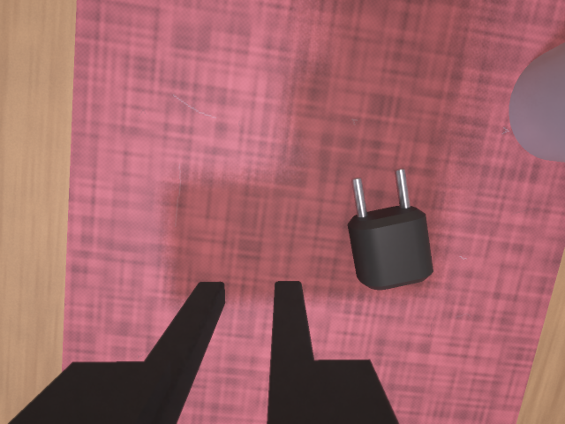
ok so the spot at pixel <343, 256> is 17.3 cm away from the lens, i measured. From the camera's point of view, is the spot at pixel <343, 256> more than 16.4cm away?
yep
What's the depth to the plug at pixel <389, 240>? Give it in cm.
14.5cm
